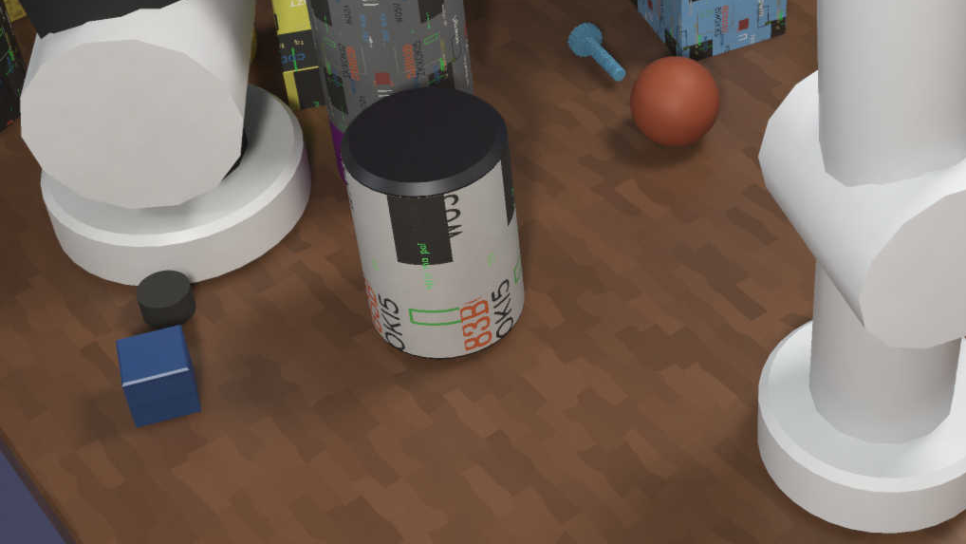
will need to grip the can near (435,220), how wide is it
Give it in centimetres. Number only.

7

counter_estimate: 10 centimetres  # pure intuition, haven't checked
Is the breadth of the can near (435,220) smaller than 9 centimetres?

yes

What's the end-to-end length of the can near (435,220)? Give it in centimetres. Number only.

13

